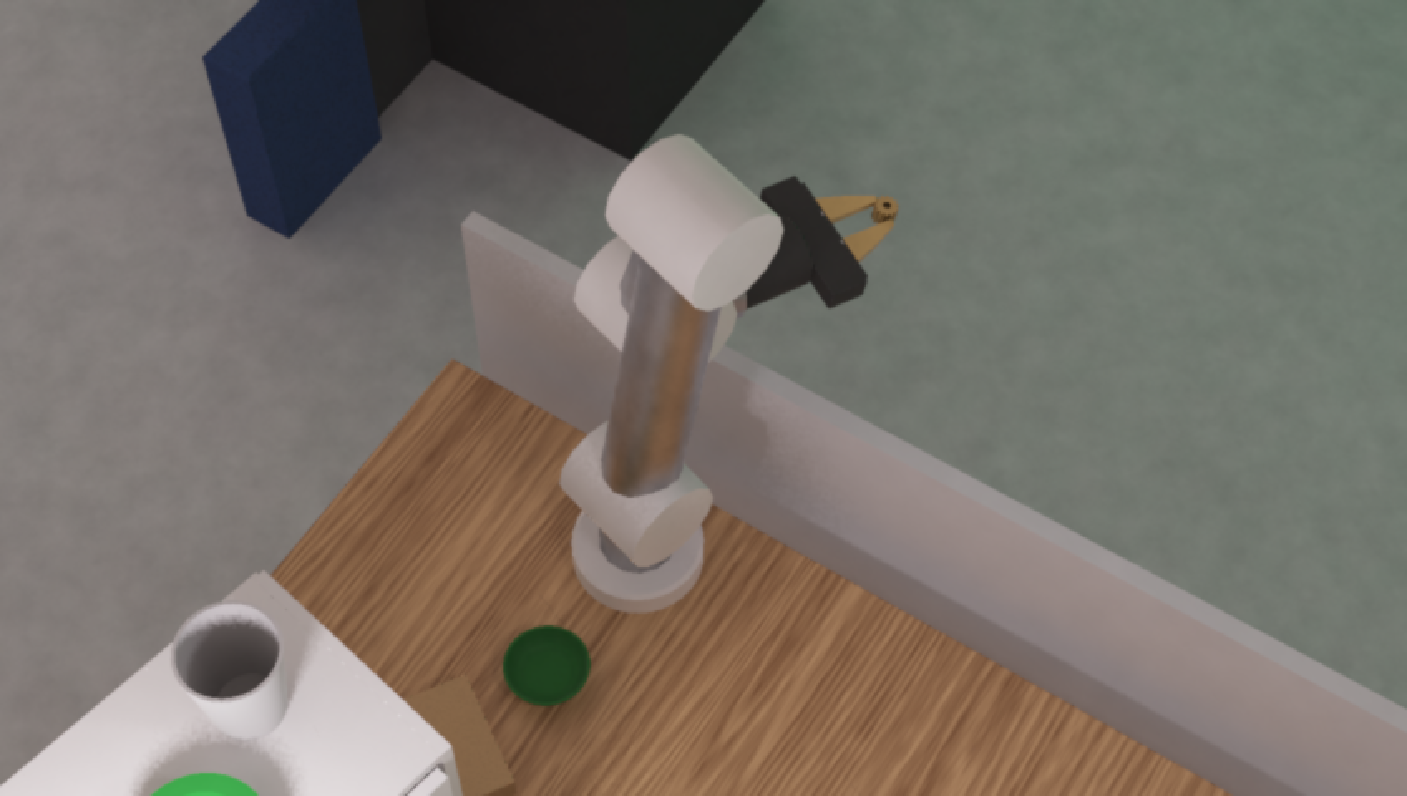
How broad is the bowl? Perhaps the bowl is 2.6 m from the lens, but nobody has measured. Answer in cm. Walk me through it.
Depth ≈ 201.6 cm
Opposite edges: (503, 665), (589, 665)
Size in pixels = 589 - 503 = 86 px
Focal length ≈ 2160 px
True size = depth · size in pixels / focal length = 201.6 · 86 / 2160 = 8.0 cm
